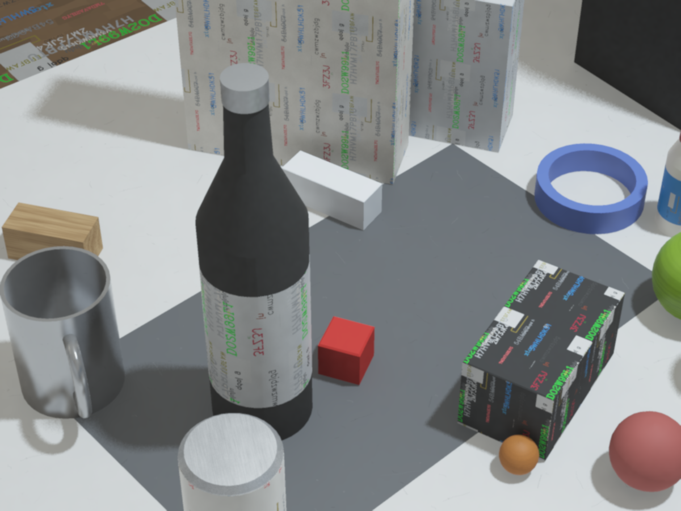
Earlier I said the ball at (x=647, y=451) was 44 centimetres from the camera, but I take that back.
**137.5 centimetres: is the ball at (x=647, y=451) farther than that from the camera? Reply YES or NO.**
NO.

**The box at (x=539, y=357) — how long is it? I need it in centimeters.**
14.3 centimetres.

